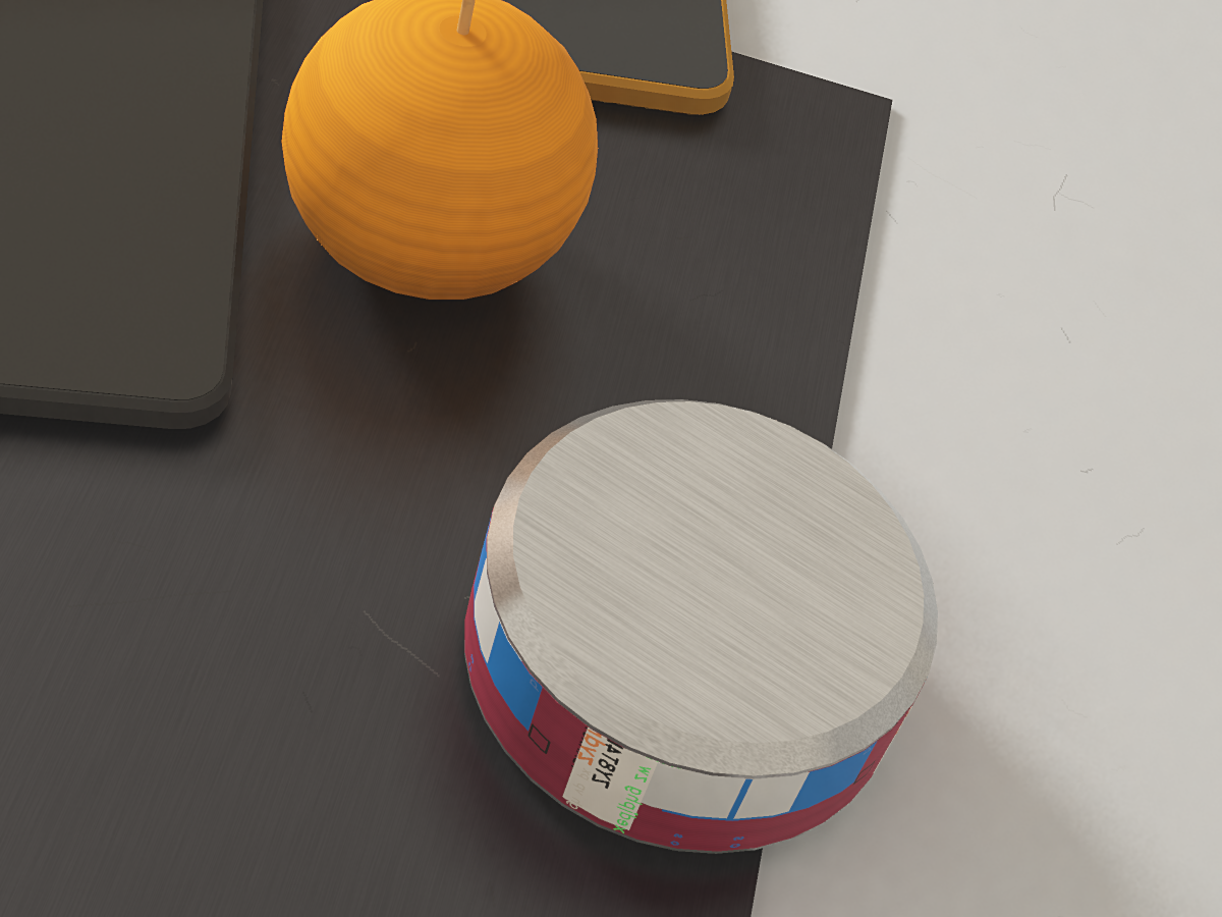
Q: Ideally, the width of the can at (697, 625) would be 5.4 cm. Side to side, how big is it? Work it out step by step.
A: Distance from the camera: about 36.9 cm
Endpoints: (489, 523), (898, 728)
Size in the image = sqrt((898 - 489)^2 + (728 - 523)^2) = 457 px
Focal length: about 2070 px
True size = distance from the camera * size in the image / focal length = 36.9 * 457 / 2070 = 8.1 cm
